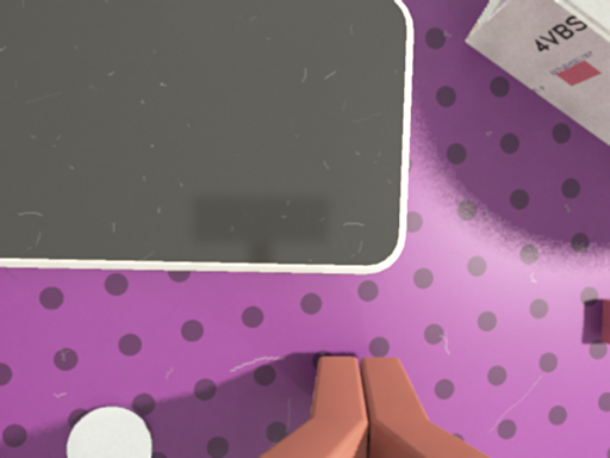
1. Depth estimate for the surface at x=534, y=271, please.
around 10.7 centimeters
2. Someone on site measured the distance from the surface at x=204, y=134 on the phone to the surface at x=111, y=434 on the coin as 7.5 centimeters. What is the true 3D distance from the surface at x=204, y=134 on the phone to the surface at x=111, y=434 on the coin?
7.5 centimeters
